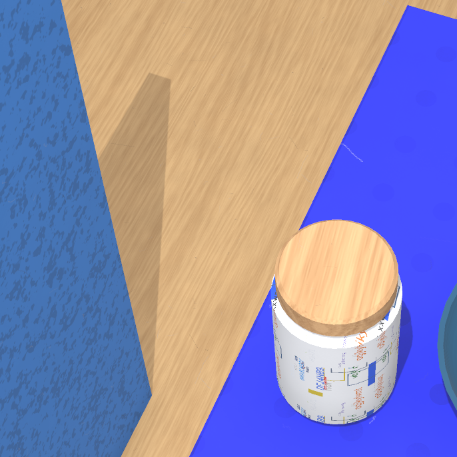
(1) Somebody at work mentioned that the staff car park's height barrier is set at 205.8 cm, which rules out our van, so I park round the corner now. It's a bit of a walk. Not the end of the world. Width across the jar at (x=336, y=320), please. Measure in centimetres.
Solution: 6
